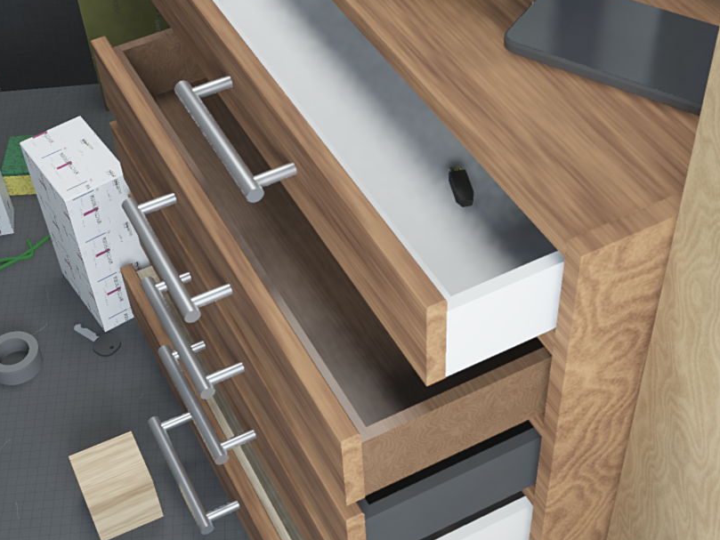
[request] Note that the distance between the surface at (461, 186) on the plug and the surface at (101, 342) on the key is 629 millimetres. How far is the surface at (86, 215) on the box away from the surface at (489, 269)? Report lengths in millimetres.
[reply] approx. 568 millimetres
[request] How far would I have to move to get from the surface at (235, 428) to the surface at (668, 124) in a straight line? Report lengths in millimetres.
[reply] approx. 635 millimetres
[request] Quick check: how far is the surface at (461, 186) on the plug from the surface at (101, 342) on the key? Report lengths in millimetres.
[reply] 629 millimetres
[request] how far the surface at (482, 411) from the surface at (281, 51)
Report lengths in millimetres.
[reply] approx. 396 millimetres
